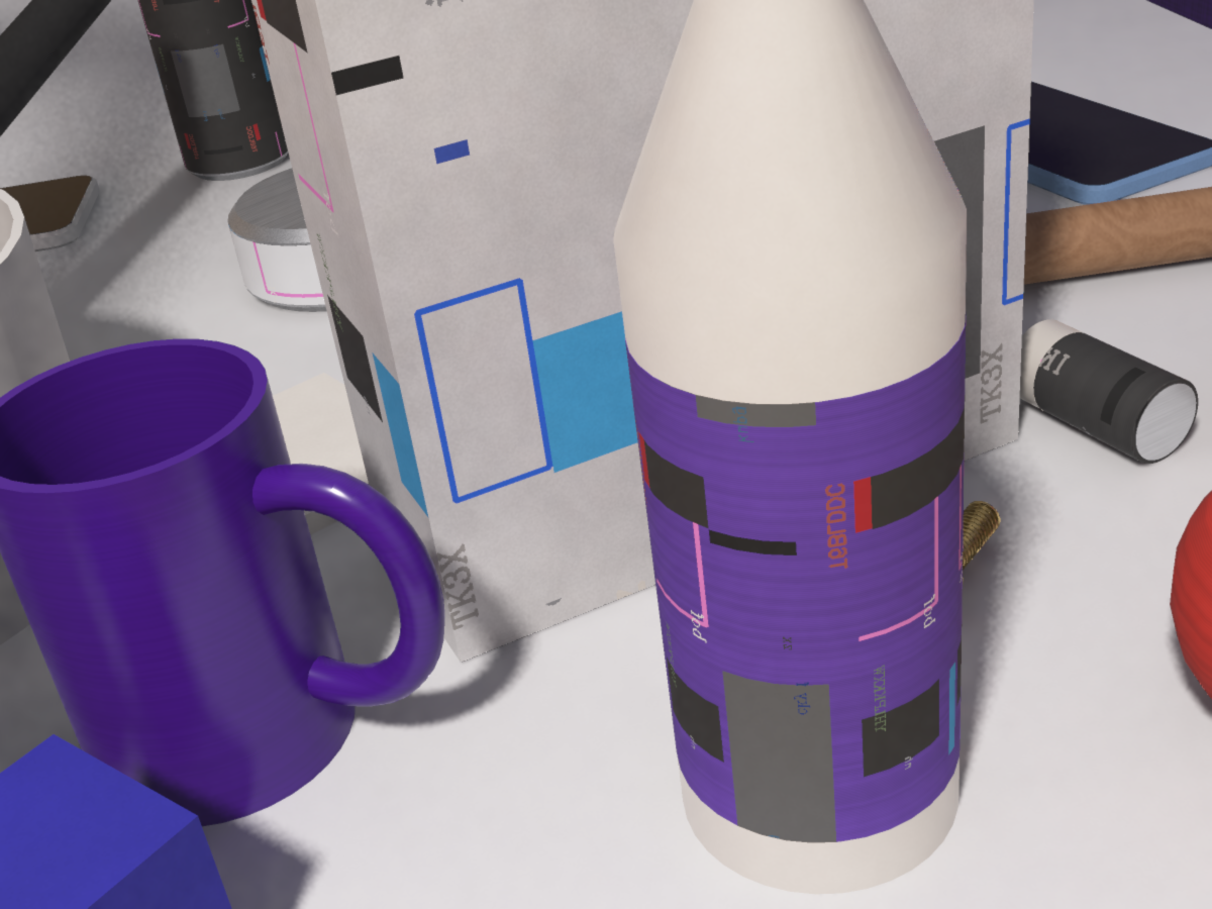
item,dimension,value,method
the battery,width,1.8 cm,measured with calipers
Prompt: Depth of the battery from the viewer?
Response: 29.5 cm

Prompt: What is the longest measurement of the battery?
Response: 3.7 cm

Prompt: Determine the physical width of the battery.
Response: 1.8 cm

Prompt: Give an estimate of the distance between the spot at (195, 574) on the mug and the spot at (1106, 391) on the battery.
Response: 18.2 cm

